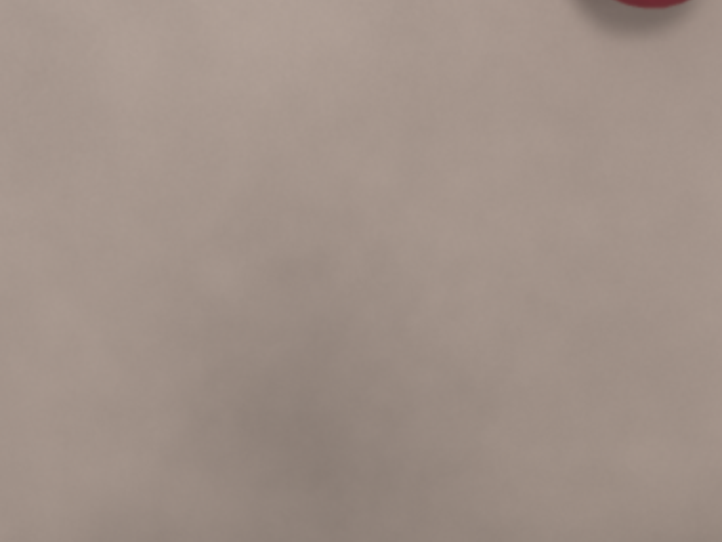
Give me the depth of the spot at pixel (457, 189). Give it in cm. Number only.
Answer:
24.6
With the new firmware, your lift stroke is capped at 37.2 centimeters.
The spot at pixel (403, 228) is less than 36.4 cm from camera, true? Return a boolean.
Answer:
True
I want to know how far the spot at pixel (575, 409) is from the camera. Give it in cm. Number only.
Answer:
26
